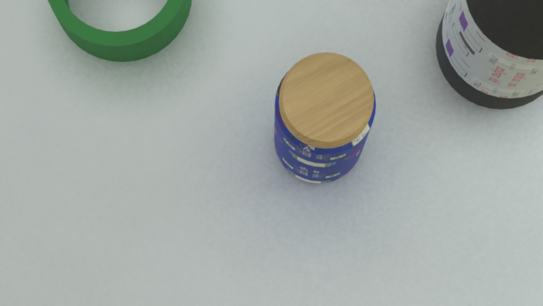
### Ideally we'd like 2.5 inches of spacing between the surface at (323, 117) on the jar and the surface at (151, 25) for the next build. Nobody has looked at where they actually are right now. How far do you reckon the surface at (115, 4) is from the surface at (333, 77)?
8.8 inches

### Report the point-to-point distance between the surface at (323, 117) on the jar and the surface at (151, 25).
6.6 inches

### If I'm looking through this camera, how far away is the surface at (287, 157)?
38.2 inches

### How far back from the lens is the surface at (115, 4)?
41.3 inches

